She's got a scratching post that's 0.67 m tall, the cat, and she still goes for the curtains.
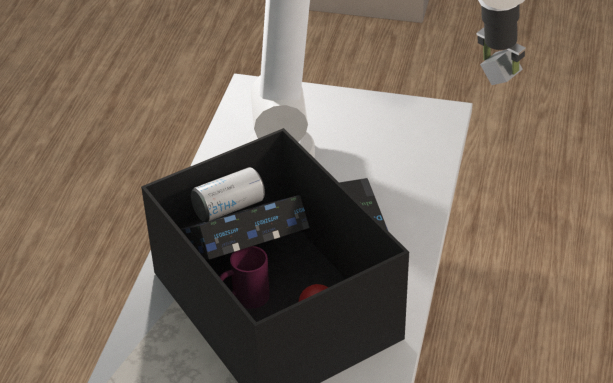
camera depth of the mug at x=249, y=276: 2.12 m
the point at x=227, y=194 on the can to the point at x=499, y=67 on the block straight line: 0.64 m
